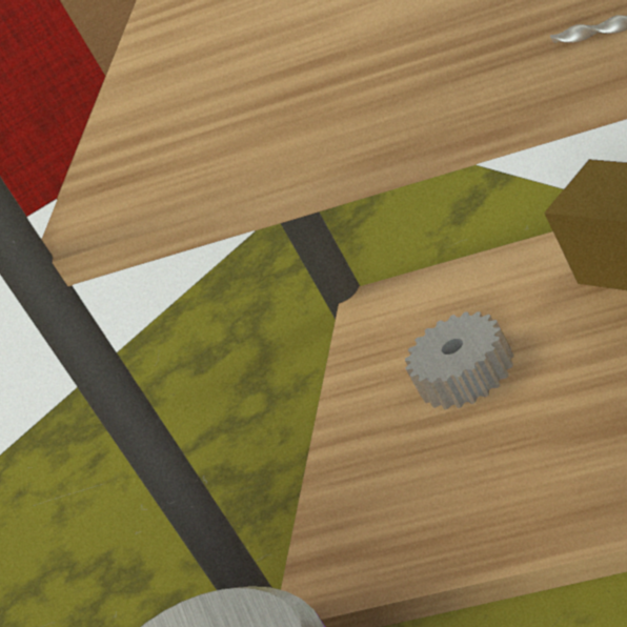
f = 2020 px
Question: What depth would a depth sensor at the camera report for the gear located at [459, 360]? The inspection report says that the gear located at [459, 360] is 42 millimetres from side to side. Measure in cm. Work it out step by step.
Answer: Actual size = 4.2 cm (as stated)
Endpoints: (415, 384), (504, 336)
Apparent size = sqrt((504 - 415)^2 + (384 - 336)^2) = 101 px
Distance = focal length * actual size / apparent size = 2020 * 4.2 / 101 = 84.0 cm
